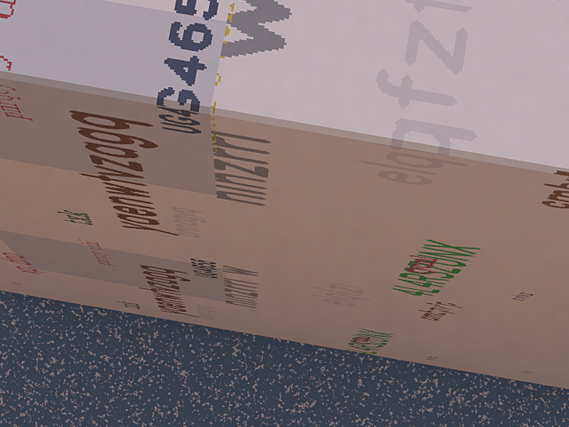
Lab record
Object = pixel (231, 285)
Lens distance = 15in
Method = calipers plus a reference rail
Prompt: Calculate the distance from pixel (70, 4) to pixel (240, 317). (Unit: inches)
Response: 9.8in

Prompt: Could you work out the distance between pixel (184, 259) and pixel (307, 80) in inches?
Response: 5.8in

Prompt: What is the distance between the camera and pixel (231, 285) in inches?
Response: 15in

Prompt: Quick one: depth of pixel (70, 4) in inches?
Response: 8.2in

